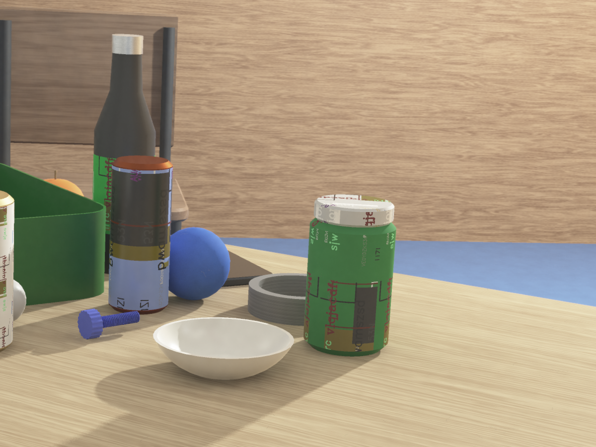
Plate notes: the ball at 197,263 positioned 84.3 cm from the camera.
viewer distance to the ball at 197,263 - 84.3 cm
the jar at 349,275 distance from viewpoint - 75.1 cm
